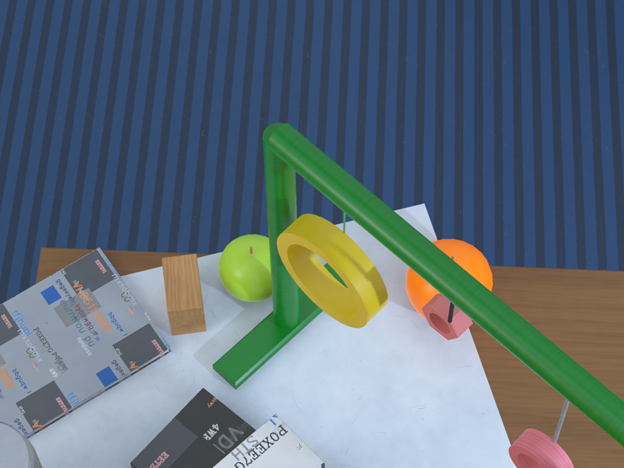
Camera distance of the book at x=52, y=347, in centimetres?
around 147.9 centimeters
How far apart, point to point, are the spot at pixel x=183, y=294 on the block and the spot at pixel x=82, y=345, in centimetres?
around 10.7 centimeters
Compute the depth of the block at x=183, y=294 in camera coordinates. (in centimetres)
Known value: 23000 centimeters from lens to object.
That 23000 centimeters doesn't fit this picture. I'd estimate 145.8 centimeters.
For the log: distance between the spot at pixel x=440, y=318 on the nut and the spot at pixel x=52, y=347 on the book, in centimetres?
around 41.3 centimeters
